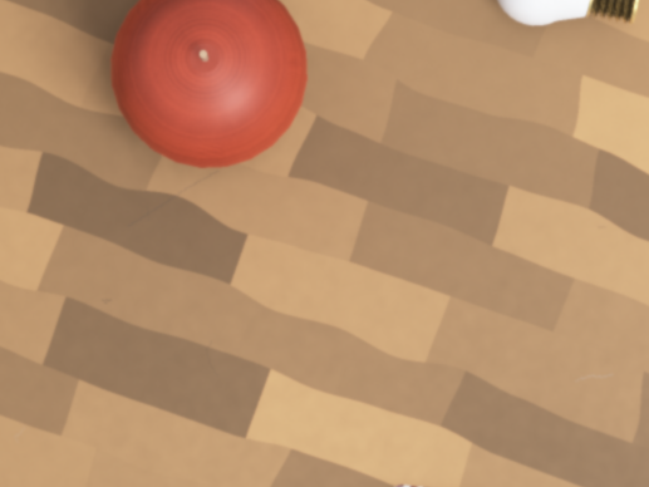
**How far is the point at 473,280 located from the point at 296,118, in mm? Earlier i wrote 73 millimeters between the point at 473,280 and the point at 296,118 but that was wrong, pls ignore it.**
85

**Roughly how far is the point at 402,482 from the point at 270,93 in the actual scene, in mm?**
148

